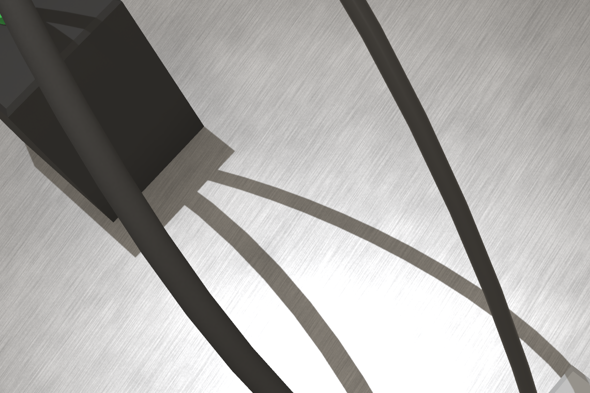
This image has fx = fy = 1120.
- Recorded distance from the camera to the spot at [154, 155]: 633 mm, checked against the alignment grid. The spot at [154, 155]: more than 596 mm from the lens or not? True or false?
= true
